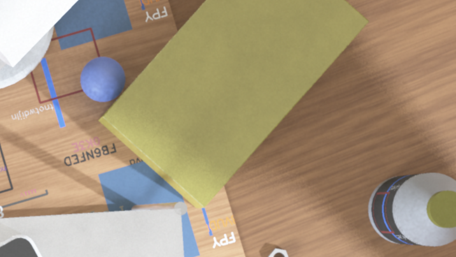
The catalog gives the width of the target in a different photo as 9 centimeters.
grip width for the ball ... 4 centimeters
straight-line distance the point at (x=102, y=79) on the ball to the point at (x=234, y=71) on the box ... 12 centimeters
